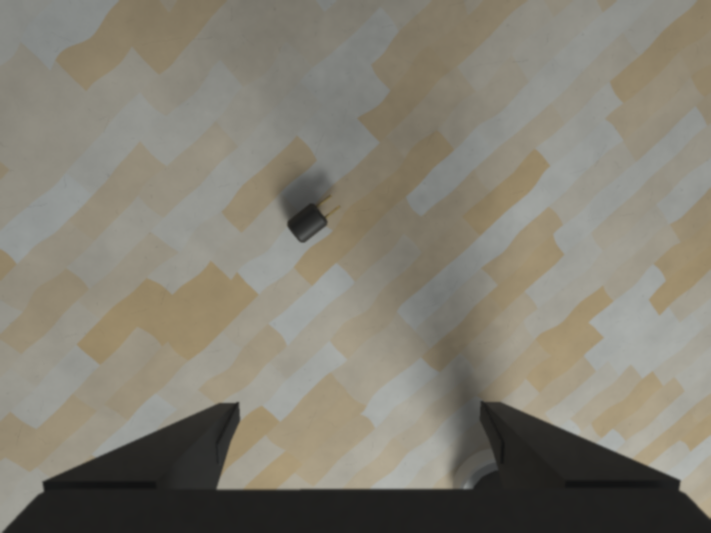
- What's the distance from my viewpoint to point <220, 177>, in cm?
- 44.5 centimetres
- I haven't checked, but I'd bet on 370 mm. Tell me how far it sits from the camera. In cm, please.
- 44.5 centimetres
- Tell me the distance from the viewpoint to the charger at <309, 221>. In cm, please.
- 44.4 centimetres
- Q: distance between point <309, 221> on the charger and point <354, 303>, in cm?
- 10.3 centimetres
